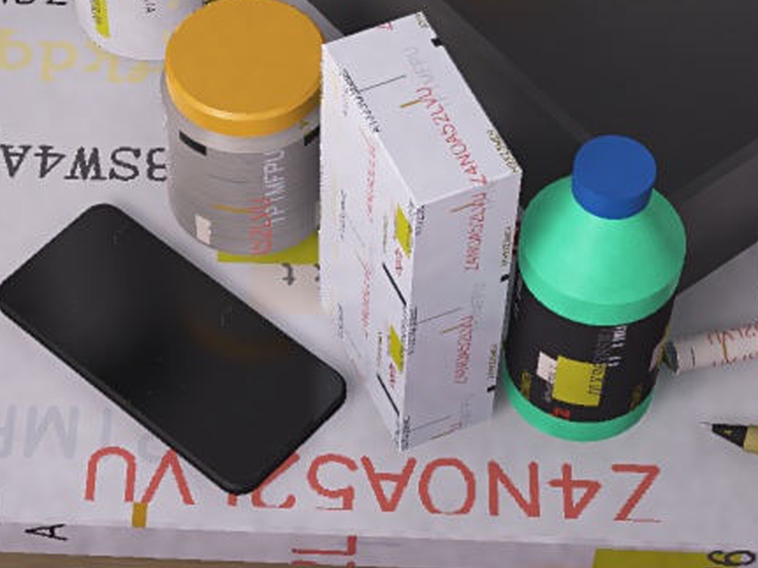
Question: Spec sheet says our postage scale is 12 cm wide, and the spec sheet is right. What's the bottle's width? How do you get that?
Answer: Distance from the camera ≈ 89.8 cm
Opposite edges: (514, 277), (674, 299)
Apparent size = √((674 − 514)² + (299 − 277)²) = 162 px
Focal length ≈ 2310 px
True size = distance from the camera × apparent size ÷ focal length = 89.8 × 162 ÷ 2310 = 6.3 cm
